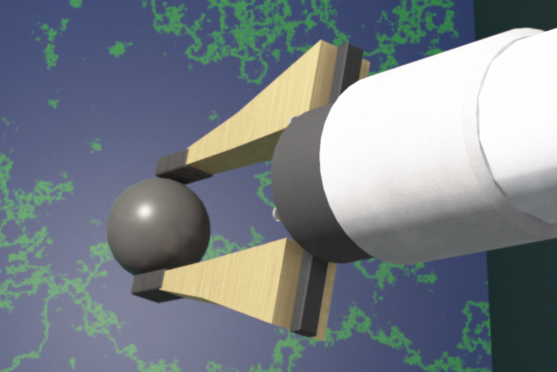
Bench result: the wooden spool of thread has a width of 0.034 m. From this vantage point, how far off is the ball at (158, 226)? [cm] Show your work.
Real size: about 4.2 cm
Opposite edges: (106, 233), (208, 216)
Size in the image = sqrt((208 - 106)^2 + (233 - 216)^2) = 103 px
Focal length: about 1720 px
Distance from the camera = focal length * real size / size in the image = 1720 * 4.2 / 103 = 70.1 cm
